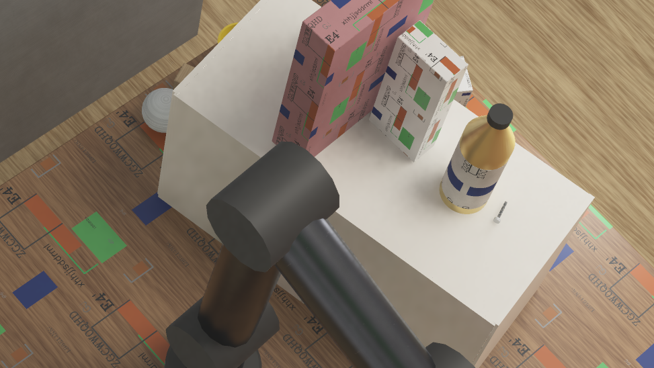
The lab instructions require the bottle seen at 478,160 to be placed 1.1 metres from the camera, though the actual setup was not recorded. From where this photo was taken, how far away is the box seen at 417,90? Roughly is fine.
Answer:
Its depth is about 2.2 metres.
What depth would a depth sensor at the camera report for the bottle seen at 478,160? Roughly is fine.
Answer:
That's 2.1 metres.
